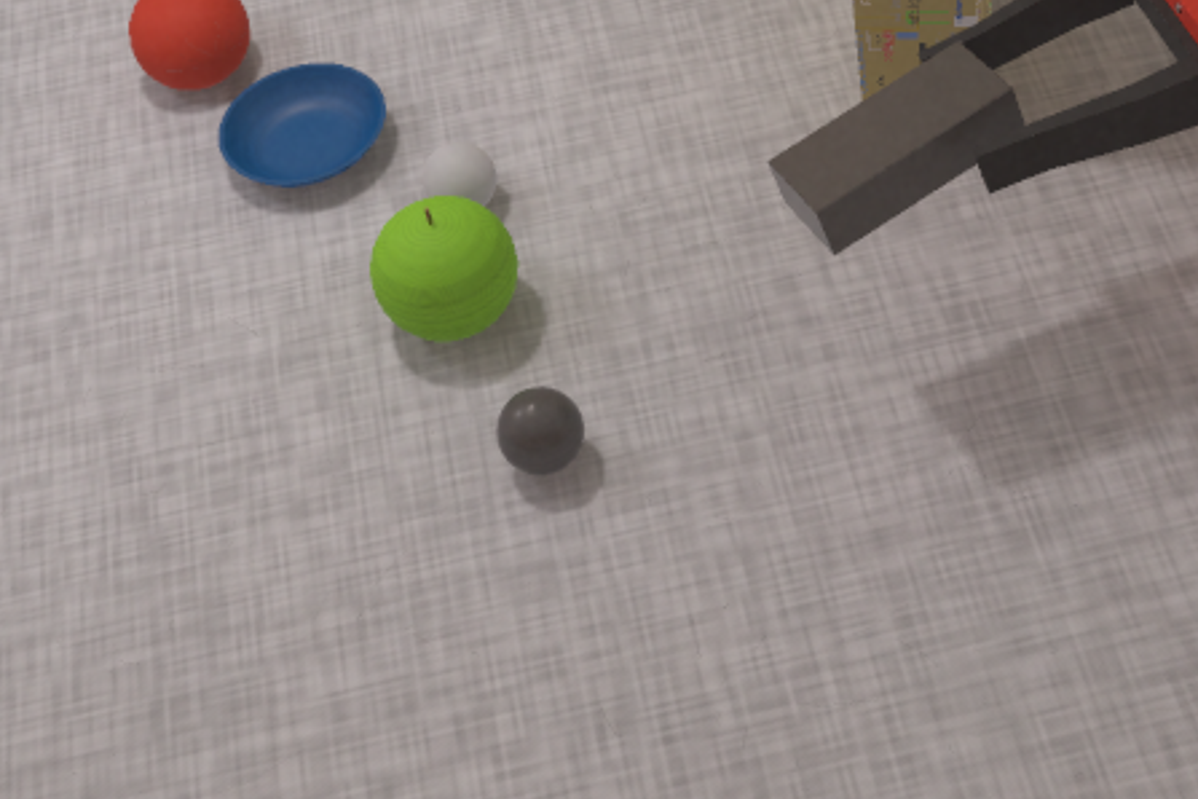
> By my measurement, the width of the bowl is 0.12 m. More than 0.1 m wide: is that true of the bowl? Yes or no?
yes
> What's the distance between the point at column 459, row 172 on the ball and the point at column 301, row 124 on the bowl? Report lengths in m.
It comes to 0.17 m.
